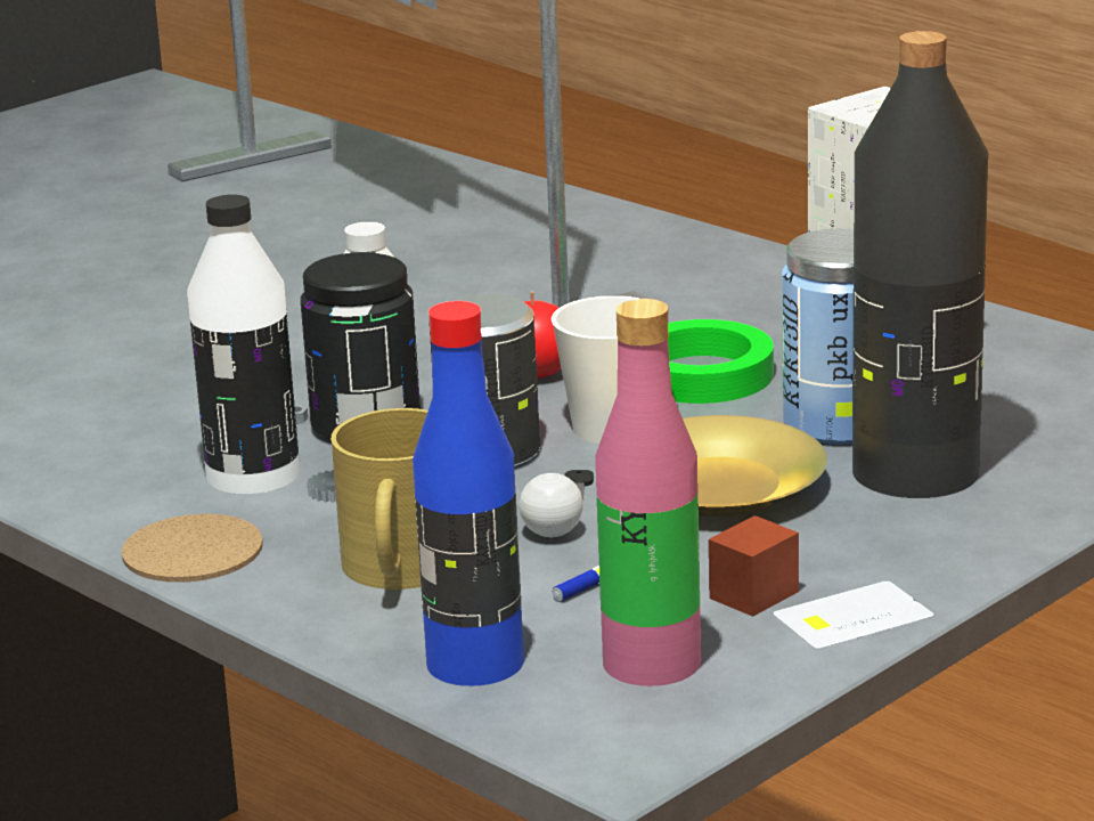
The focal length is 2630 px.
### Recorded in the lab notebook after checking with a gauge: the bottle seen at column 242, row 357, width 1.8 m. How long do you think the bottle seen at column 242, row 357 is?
roughly 0.21 m

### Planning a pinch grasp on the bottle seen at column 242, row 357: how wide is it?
It looks closer to 0.07 m, so I'd double-check that 1.8 m.

